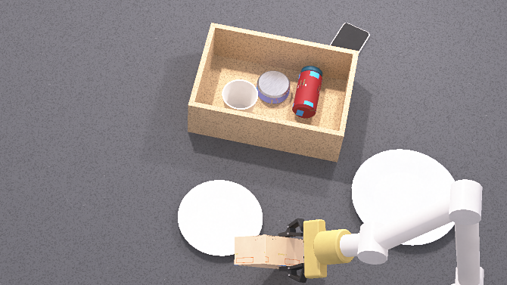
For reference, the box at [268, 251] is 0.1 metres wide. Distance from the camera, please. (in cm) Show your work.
Actual size = 10.0 cm, as given
Edges: (269, 235), (269, 267)
Size in the image = 267 - 235 = 32 px
Focal length ≈ 1090 px
Depth = focal length * actual size / size in the image = 1090 * 10.0 / 32 = 340.6 cm
